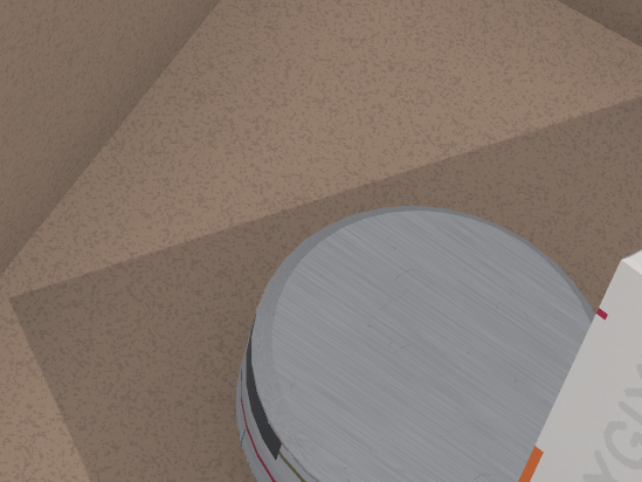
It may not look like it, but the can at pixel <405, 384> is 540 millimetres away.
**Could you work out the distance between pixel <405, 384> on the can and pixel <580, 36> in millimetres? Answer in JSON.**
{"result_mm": 163}

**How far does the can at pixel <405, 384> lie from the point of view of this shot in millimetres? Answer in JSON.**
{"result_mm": 540}

